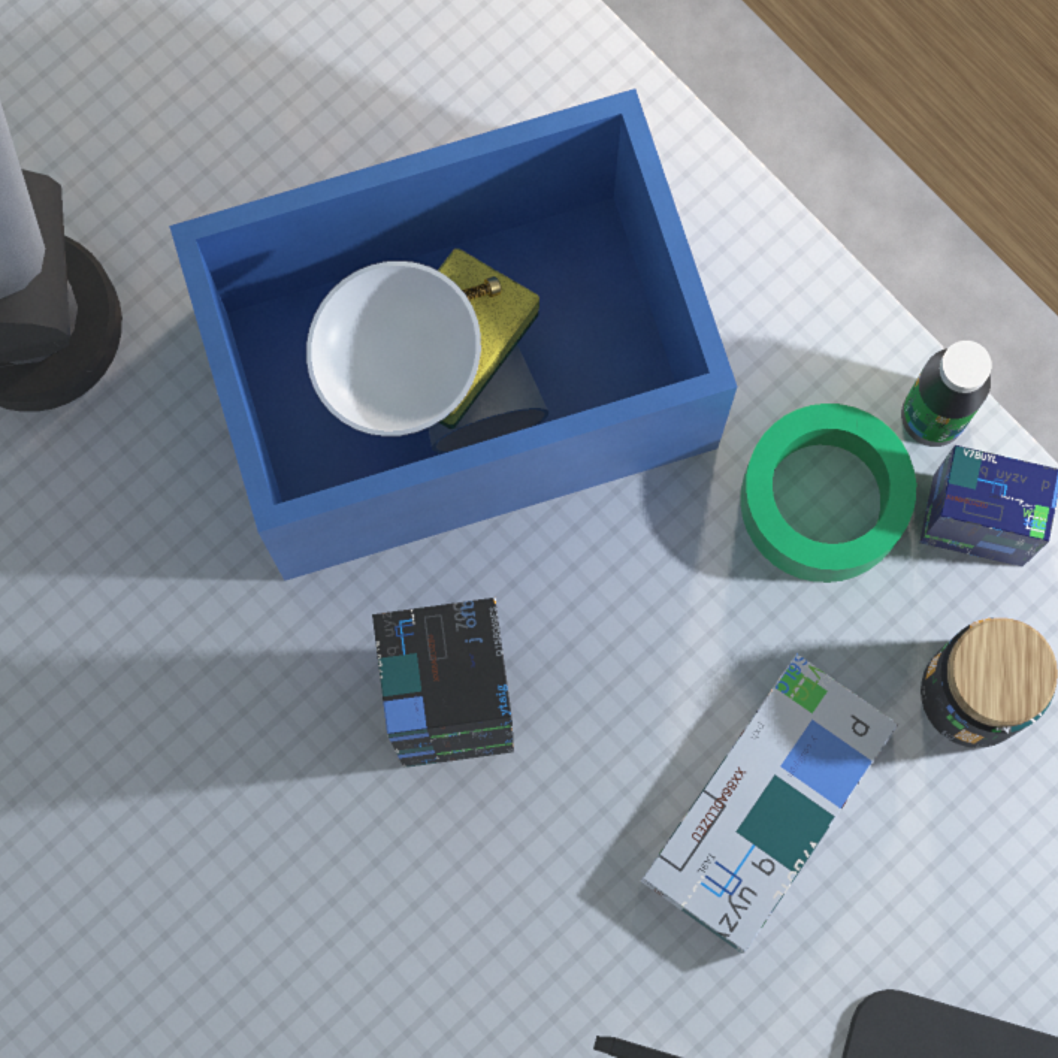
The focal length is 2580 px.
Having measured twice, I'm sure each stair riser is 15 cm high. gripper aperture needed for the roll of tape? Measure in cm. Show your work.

Distance ≈ 166.3 cm
Edges: (756, 445), (898, 539)
Size in pixels = √((898 - 756)² + (539 - 445)²) = 170 px
Actual size = distance × size in pixels / focal length = 166.3 × 170 / 2580 = 11.0 cm
